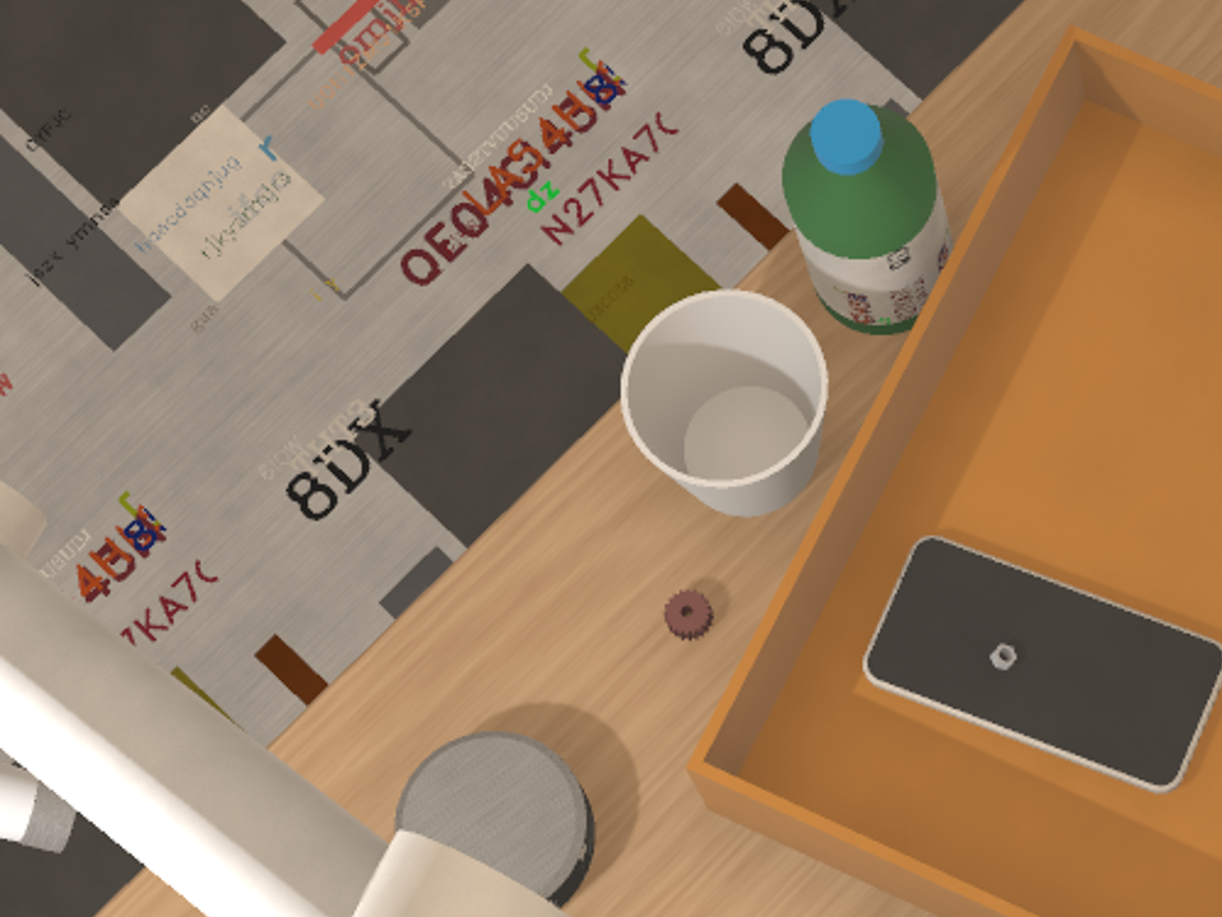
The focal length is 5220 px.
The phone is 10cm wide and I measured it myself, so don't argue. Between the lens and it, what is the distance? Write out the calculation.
True size = 10.0 cm (given)
Endpoints: (1016, 740), (1075, 587)
Size in pixels = √((1075 − 1016)² + (740 − 587)²) = 164 px
Depth = focal length × true size / size in pixels = 5220 × 10.0 / 164 = 318.3 cm
